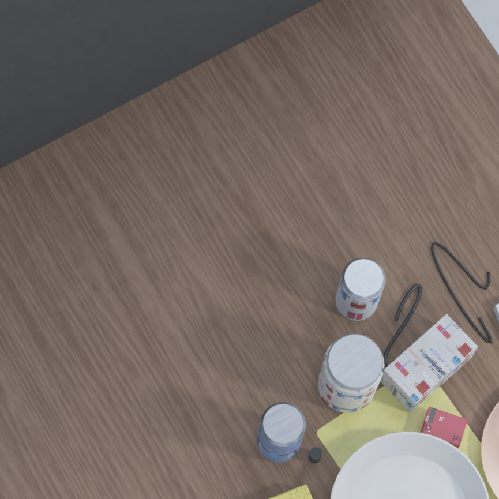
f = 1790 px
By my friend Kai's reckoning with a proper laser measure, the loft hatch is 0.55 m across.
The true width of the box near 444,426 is 0.04 m.
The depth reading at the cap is 2.67 m.
